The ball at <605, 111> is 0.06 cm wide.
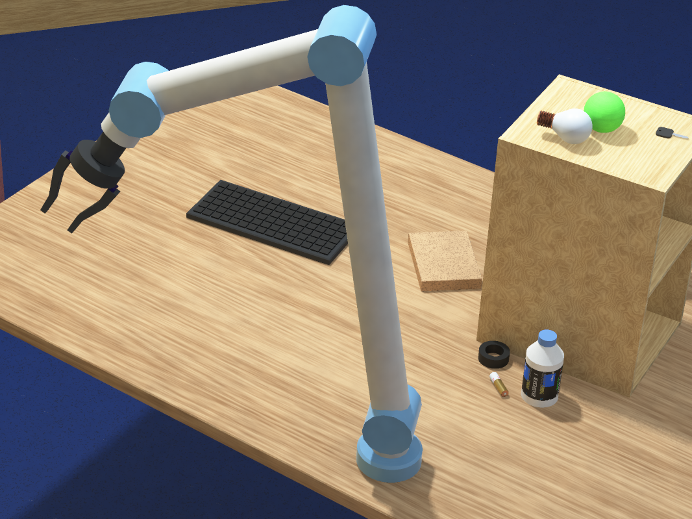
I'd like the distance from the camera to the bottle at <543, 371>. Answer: around 3.13 metres
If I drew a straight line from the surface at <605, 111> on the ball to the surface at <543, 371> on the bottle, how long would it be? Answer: around 0.44 metres
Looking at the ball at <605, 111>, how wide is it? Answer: I think there's been a mix-up: it looks like 0.06 metres, not 0.06 cm.
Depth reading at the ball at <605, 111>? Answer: around 3.04 metres
